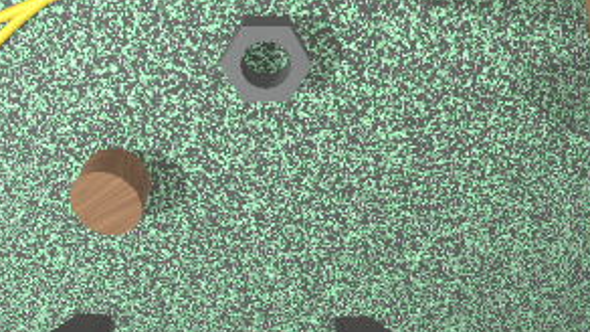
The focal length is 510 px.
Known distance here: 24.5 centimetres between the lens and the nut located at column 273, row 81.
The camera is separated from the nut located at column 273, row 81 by 24.5 centimetres.
